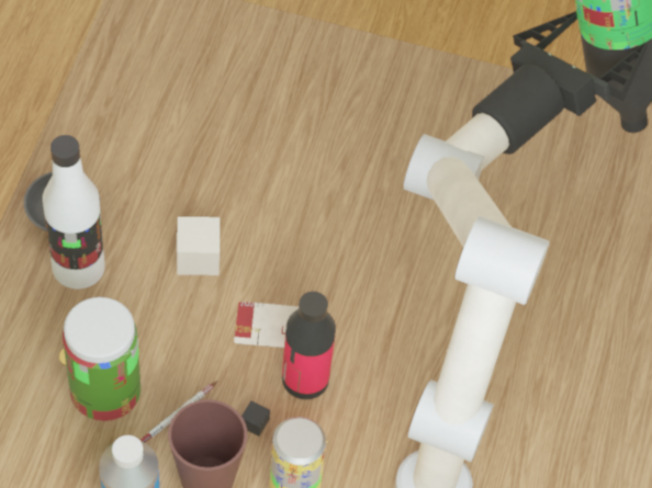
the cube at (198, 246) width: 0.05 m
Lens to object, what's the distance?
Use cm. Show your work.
True size ≈ 5.0 cm (from the question)
Endpoints: (177, 246), (218, 246)
Apparent size = 218 − 177 = 41 px
Focal length ≈ 1750 px
Distance from the camera = focal length × true size / apparent size = 1750 × 5.0 / 41 = 213.4 cm
